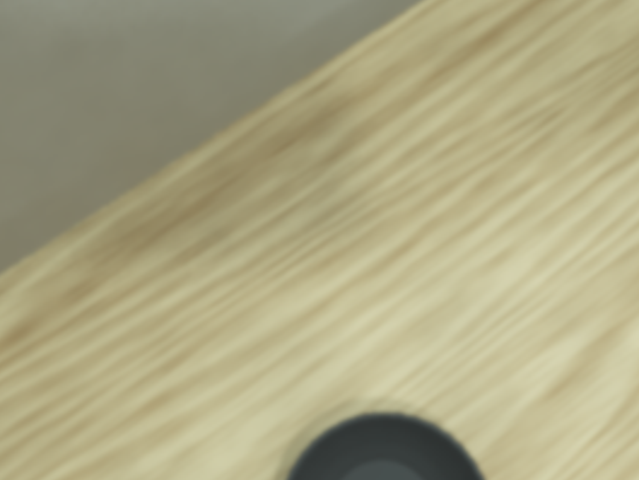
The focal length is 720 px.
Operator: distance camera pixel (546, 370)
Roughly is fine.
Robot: 0.43 m
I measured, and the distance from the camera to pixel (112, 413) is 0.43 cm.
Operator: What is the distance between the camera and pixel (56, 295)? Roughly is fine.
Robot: 0.45 m
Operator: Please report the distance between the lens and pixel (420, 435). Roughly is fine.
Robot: 0.4 m
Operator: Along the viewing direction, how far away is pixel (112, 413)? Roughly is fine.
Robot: It looks closer to 0.43 m, so I'd double-check that 0.43 cm.
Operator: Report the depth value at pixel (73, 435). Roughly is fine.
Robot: 0.43 m
